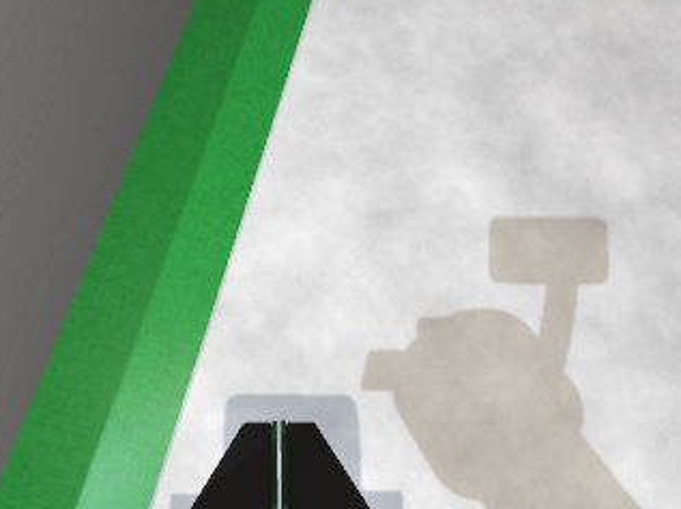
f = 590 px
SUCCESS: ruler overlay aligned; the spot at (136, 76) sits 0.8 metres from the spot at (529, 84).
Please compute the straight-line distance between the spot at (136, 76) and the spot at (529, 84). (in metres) 0.8 metres.
